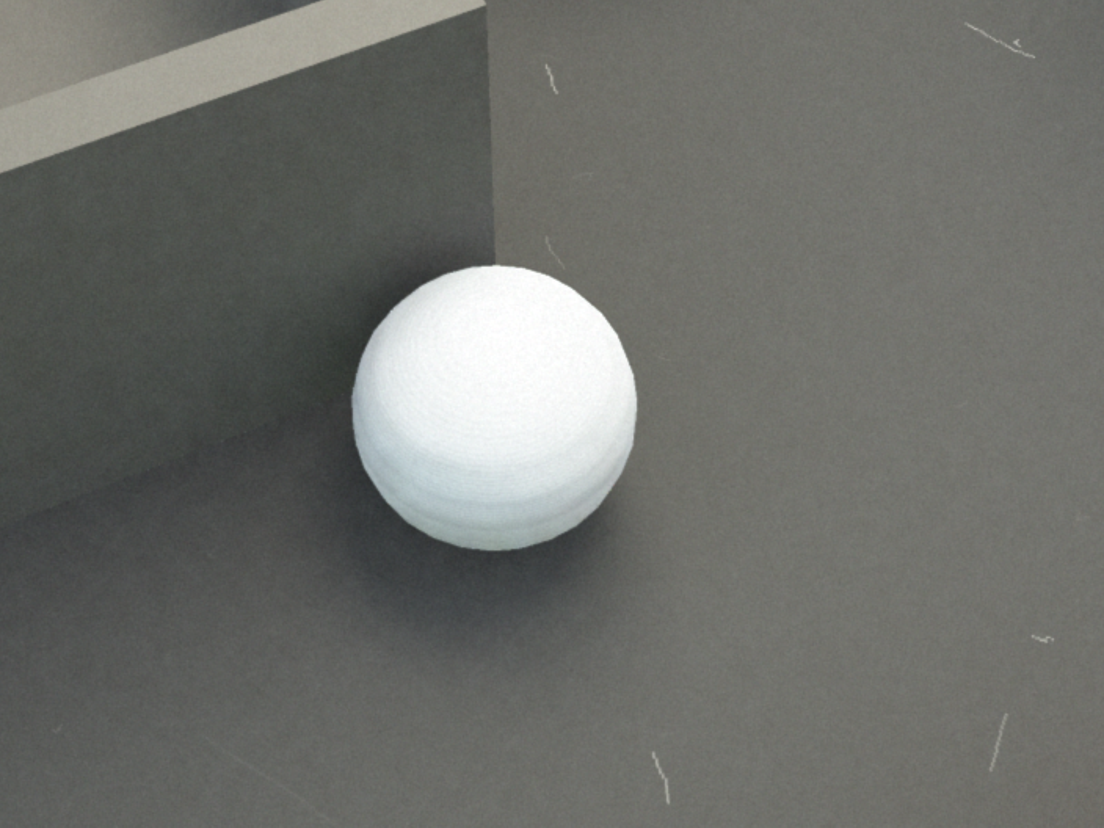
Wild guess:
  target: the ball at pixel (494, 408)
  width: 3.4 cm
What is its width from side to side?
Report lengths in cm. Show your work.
Depth ≈ 29.0 cm
Edge pixels: (353, 408), (635, 408)
Span in pixels = 635 − 353 = 282 px
Focal length ≈ 2120 px
Real span = depth × span in pixels ÷ focal length = 29.0 × 282 ÷ 2120 = 3.9 cm
